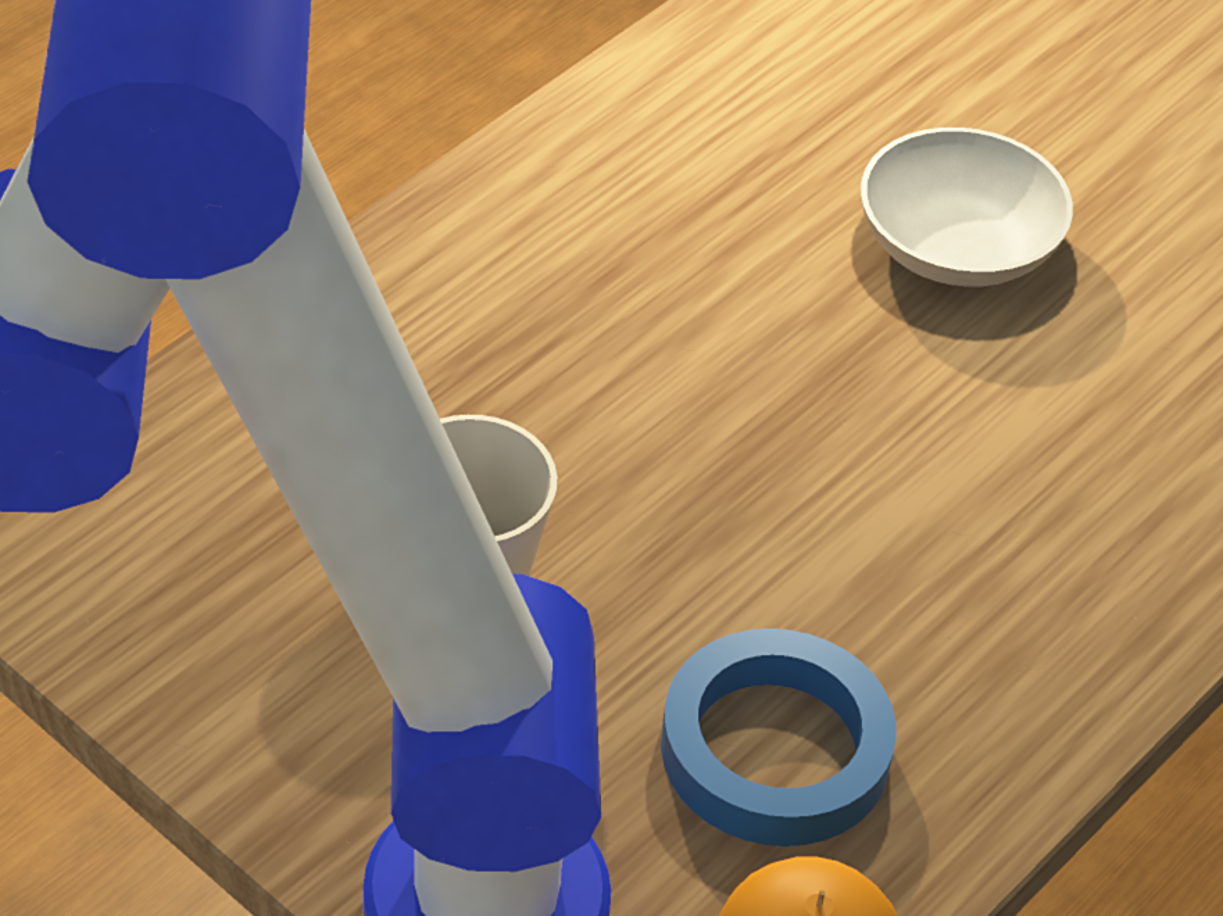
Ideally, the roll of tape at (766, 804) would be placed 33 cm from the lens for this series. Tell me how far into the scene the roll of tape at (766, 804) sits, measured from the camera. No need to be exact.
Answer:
124 cm
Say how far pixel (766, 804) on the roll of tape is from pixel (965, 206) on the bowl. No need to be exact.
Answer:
44 cm
